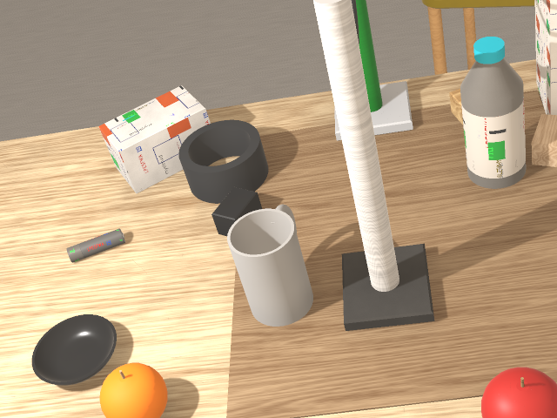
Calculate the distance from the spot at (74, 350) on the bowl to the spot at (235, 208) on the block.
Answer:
roughly 229 millimeters
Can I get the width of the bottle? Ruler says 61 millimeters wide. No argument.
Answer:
61 millimeters
